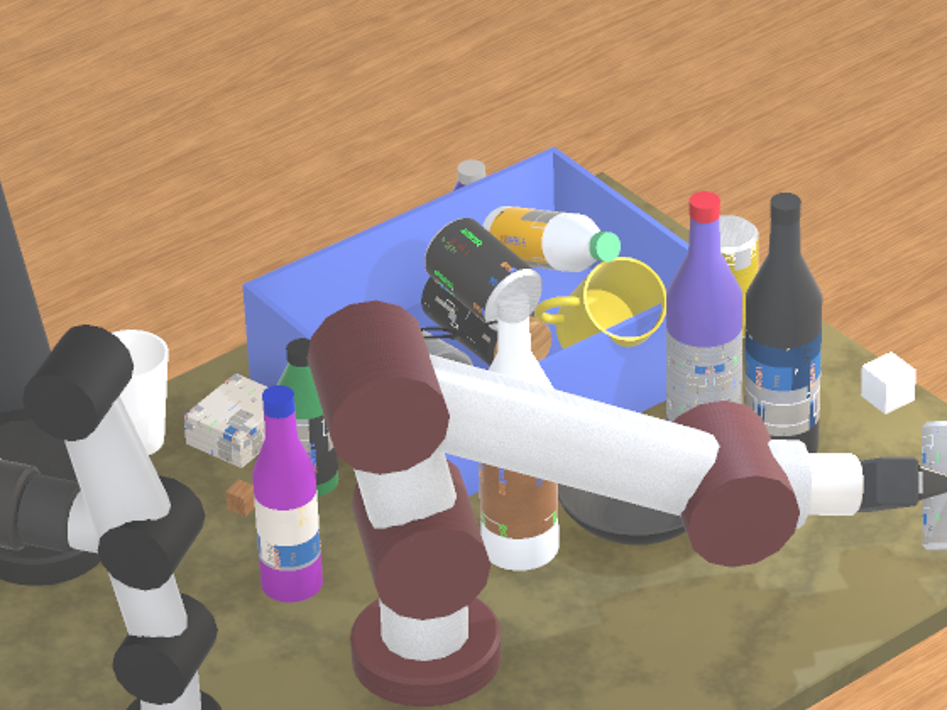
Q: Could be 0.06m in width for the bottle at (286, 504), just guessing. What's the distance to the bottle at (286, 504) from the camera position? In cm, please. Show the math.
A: True size ≈ 5.8 cm
Edges: (254, 495), (314, 491)
Apparent size = √((314 − 254)² + (495 − 491)²) = 60 px
Focal length ≈ 4110 px
Distance from the camera = focal length × true size / apparent size = 4110 × 5.8 / 60 = 397.3 cm
